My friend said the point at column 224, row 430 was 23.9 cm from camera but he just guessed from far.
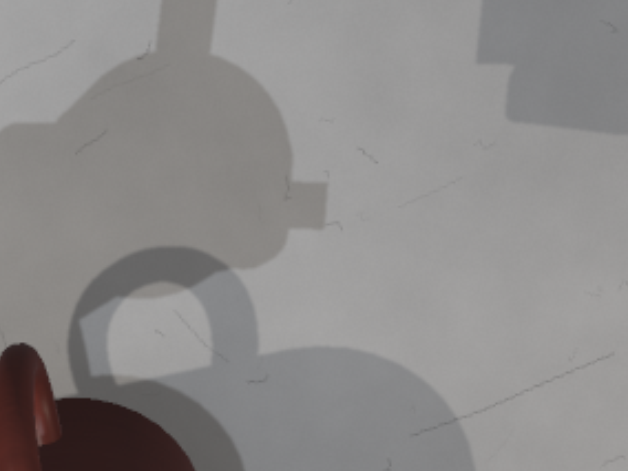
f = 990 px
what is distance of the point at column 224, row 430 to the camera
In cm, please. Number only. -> 31.5
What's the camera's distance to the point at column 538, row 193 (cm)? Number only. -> 31.9
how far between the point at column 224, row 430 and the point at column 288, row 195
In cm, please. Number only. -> 7.6
